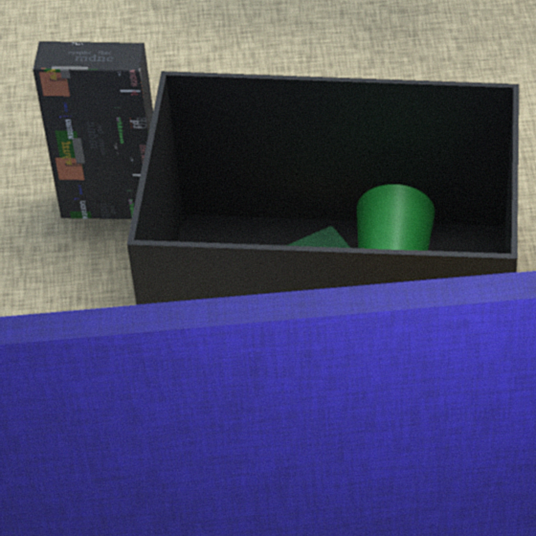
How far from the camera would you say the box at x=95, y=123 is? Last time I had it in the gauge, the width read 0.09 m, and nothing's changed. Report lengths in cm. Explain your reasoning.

True size = 9.0 cm (your figure)
Opposite edges: (44, 130), (148, 130)
Size in pixels = 148 − 44 = 104 px
Focal length ≈ 1900 px
Depth = focal length × true size ÷ size in pixels = 1900 × 9.0 ÷ 104 = 164.4 cm
